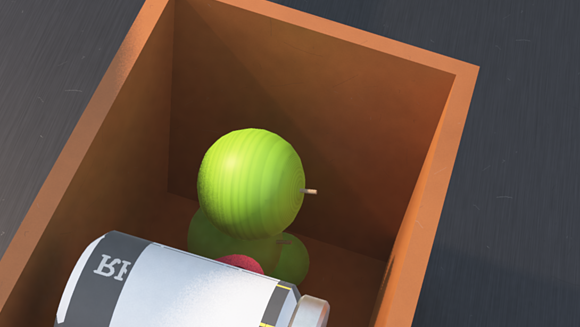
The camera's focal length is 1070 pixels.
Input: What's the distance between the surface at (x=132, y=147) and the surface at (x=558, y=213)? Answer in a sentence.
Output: The segment joining the surface at (x=132, y=147) and the surface at (x=558, y=213) has a length of 37 cm.
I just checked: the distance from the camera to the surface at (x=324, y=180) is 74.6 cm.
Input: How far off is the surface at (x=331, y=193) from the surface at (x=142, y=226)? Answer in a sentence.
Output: Measured in 3D, the distance from the surface at (x=142, y=226) to the surface at (x=331, y=193) is 13.8 cm.
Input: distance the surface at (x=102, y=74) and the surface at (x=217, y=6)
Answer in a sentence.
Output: The distance from the surface at (x=102, y=74) to the surface at (x=217, y=6) is 26.2 cm.
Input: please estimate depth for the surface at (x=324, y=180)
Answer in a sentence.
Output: Measured from the camera, the surface at (x=324, y=180) is 74.6 cm away.
